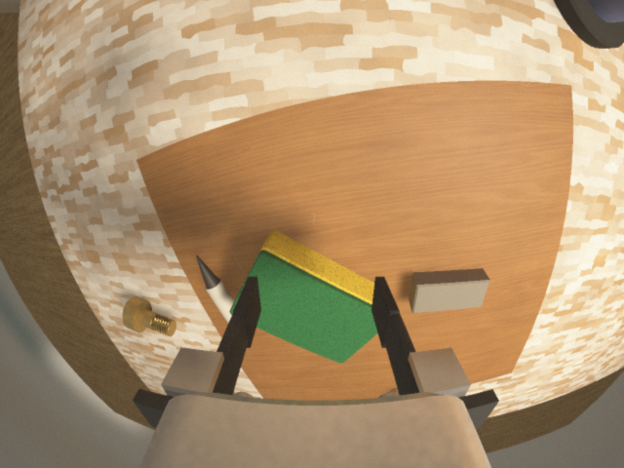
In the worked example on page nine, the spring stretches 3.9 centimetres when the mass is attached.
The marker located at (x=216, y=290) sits 21.4 centimetres from the camera.
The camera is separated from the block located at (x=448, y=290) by 18.3 centimetres.
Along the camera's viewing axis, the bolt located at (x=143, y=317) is 23.7 centimetres out.
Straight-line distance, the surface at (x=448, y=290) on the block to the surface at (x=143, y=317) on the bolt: 28.8 centimetres.
